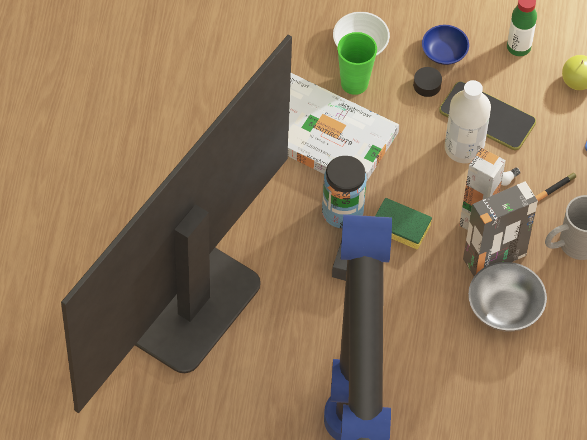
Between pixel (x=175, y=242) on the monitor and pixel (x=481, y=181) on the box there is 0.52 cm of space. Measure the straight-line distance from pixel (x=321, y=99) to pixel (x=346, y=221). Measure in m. around 0.64 meters
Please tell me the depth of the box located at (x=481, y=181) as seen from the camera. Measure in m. around 3.86 meters
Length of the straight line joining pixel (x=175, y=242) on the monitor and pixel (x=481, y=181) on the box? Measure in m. It looks closer to 0.52 meters, so I'd double-check that 0.52 cm.
